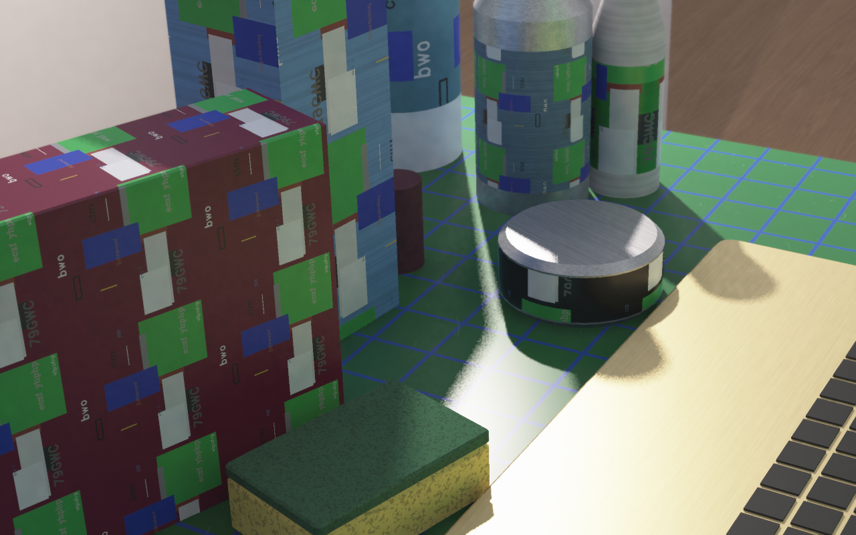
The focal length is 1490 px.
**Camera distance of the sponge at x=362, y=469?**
I'd estimate 583 millimetres.

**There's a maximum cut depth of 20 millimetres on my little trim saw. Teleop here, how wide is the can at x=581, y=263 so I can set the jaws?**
About 83 millimetres.

